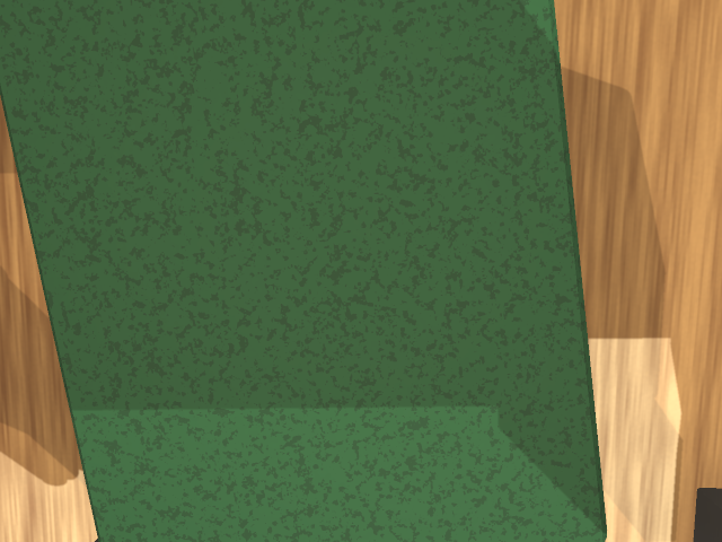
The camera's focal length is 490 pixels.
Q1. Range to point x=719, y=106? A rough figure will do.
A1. 8 cm.

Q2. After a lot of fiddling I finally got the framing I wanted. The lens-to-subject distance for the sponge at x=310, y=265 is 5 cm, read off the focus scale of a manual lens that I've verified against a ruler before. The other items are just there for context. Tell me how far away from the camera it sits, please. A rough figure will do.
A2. 5 cm.

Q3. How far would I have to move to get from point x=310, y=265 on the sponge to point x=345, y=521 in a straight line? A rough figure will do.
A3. 3 cm.

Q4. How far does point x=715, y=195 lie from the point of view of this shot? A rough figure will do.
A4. 8 cm.

